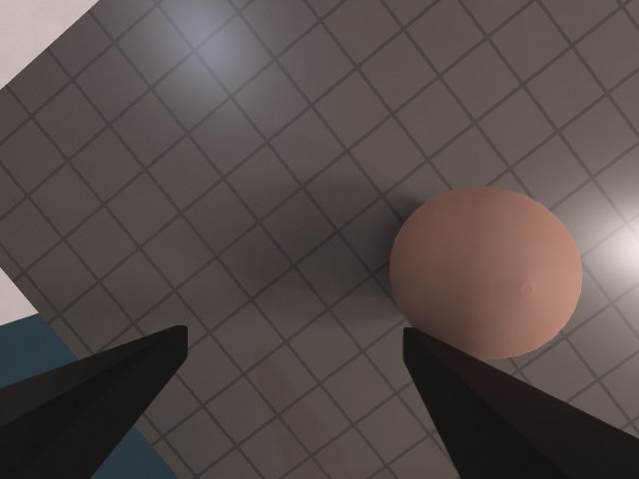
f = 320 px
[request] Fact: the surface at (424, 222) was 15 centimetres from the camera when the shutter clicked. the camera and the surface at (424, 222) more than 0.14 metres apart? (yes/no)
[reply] yes
